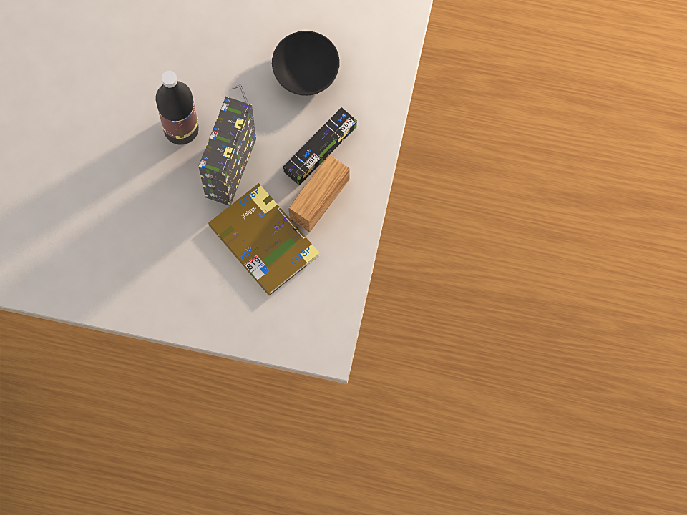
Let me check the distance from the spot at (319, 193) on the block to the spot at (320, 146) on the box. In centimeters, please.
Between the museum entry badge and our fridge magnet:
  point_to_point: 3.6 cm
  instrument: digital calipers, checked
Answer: 12
